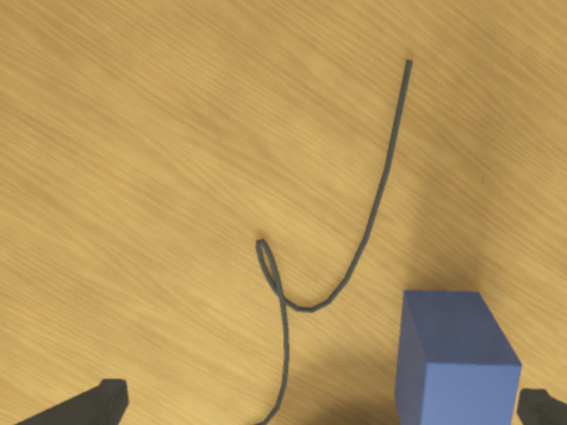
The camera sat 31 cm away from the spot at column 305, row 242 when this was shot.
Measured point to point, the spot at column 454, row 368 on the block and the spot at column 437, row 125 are 13 cm apart.
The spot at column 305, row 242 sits 31 cm from the camera.
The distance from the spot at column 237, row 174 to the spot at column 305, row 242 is 6 cm.
